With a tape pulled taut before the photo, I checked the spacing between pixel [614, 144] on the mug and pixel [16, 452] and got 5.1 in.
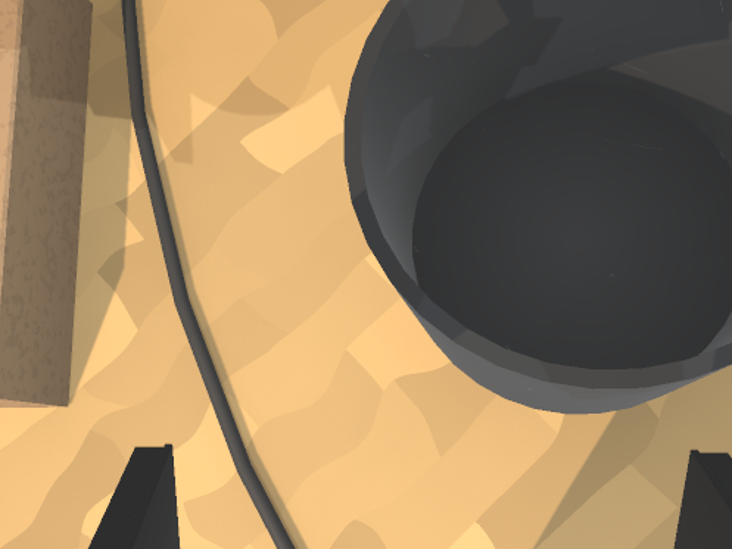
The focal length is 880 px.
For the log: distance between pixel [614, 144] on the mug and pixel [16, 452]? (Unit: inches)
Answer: 5.1 in
